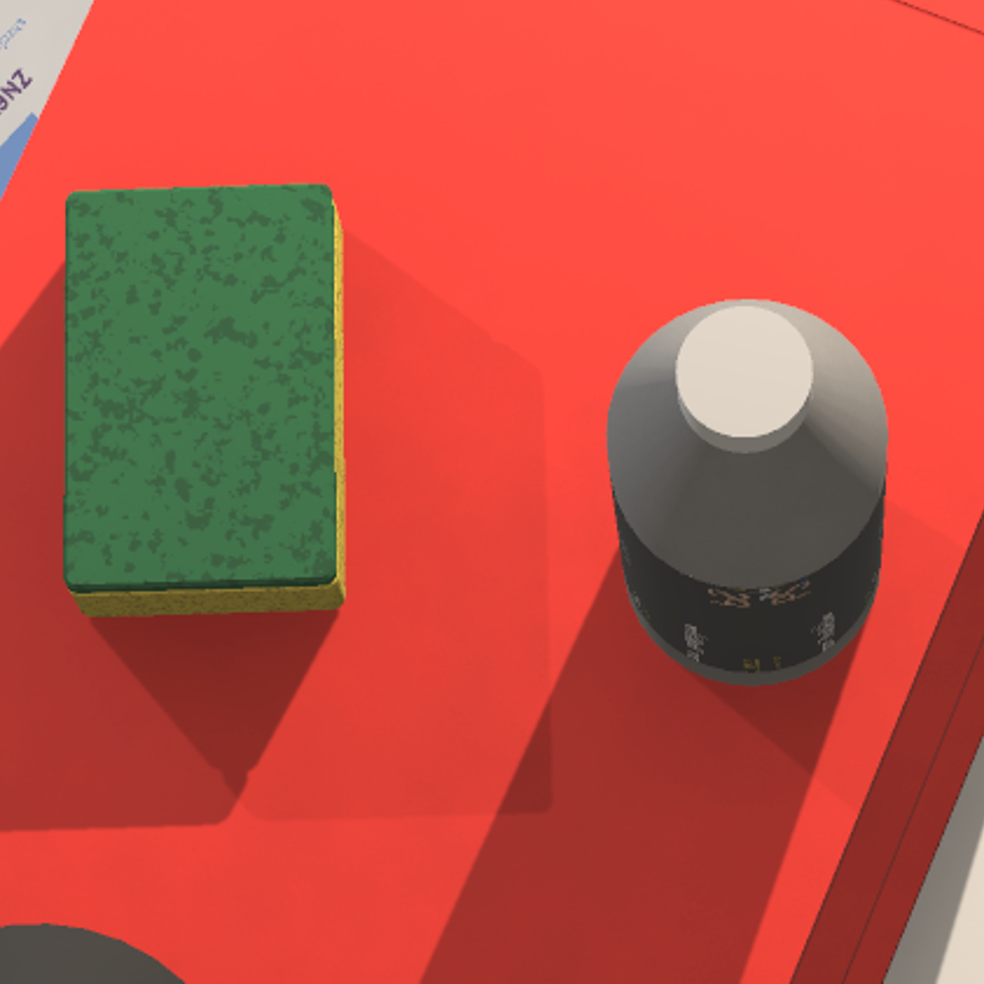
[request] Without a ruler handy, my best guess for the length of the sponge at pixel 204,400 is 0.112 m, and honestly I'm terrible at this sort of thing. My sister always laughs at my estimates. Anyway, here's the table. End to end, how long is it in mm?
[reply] Approximately 106 millimeters.
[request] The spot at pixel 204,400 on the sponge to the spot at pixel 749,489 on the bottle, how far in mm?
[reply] It comes to 181 millimeters.
